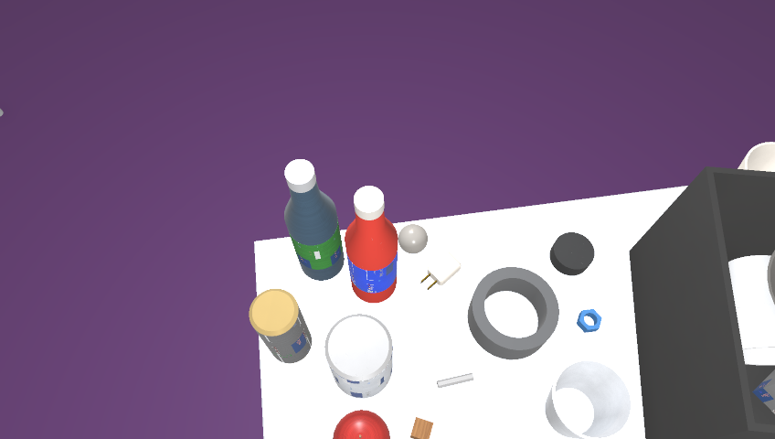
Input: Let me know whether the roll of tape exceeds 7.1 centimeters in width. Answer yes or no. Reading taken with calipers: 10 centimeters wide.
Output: yes
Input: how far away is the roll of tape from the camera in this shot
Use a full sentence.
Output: The distance from the camera to the roll of tape is 73.3 centimeters.
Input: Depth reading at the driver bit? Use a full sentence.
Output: The camera is separated from the driver bit by 69.9 centimeters.
